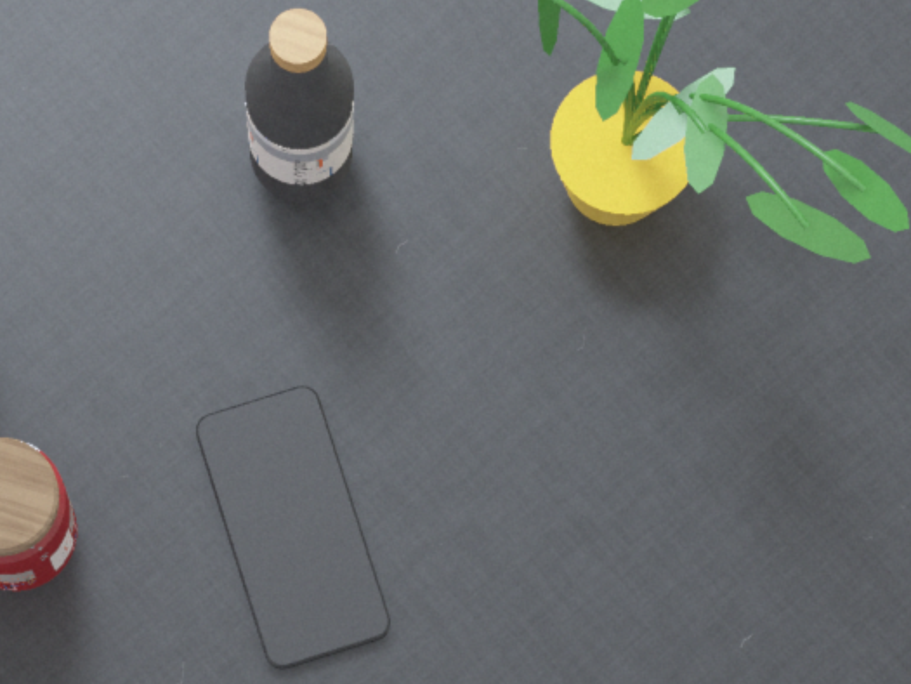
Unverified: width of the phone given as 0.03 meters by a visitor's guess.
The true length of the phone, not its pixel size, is 0.15 meters.
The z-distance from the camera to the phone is 2.14 meters.
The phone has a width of 0.07 meters.
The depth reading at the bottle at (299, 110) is 2.03 meters.
